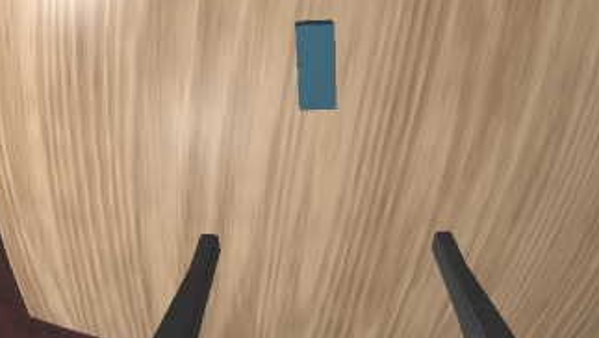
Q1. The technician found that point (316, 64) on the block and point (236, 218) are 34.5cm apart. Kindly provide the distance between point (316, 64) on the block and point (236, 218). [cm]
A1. 34.5cm

